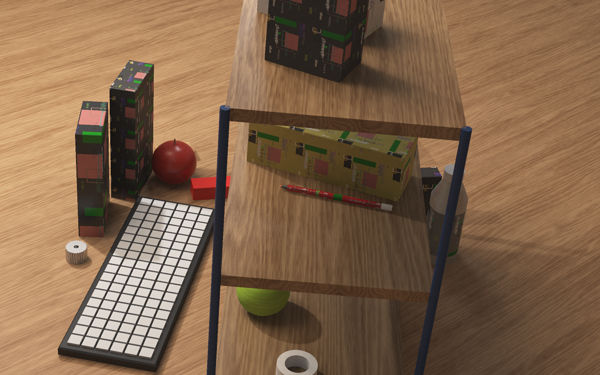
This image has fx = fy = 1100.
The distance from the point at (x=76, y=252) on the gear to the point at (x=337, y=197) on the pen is 0.43 meters.
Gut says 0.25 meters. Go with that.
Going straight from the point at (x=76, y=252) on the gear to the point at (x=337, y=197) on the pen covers 0.43 meters.
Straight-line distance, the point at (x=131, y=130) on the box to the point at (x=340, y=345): 0.46 meters.
